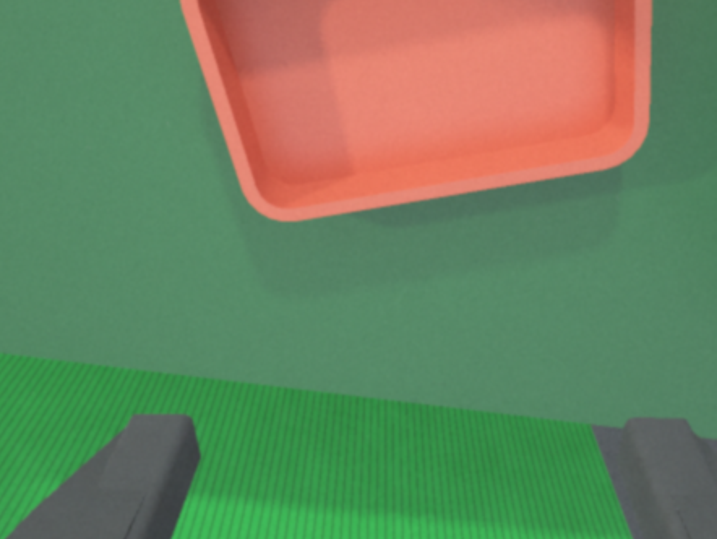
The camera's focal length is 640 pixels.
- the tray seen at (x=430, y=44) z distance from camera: 12.4 in
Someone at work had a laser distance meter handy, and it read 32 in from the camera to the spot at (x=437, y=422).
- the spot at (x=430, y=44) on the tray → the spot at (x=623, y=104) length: 4 in
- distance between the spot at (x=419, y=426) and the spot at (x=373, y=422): 2.3 in
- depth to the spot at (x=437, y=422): 32 in
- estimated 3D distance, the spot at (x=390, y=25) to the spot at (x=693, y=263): 9.2 in
